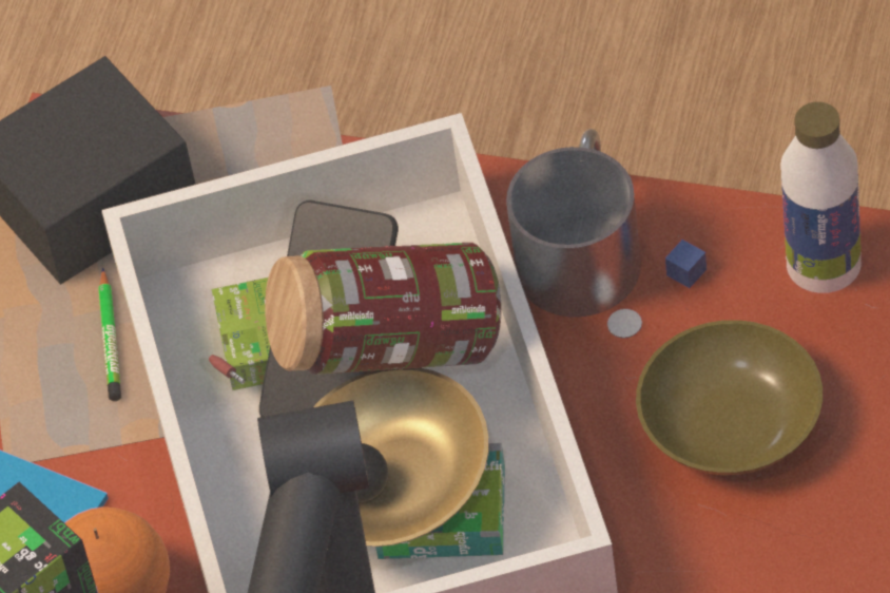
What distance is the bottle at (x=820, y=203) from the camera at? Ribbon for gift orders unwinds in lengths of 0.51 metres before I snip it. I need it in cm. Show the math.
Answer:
True size ≈ 5.1 cm
Edge pixels: (782, 198), (858, 195)
Size in pixels = sqrt((858 - 782)^2 + (198 - 195)^2) = 76 px
Focal length ≈ 4510 px
Distance from the camera = focal length * true size / size in pixels = 4510 * 5.1 / 76 = 302.6 cm
